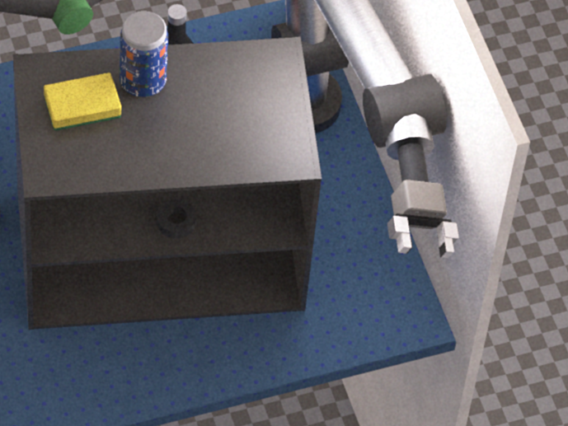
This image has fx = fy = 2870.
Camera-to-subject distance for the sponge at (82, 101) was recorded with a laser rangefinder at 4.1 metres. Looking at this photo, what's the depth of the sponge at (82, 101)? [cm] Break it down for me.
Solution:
Distance from the camera: about 410.0 cm (from the question)
There's nothing to calculate: the depth is 410.0 cm.
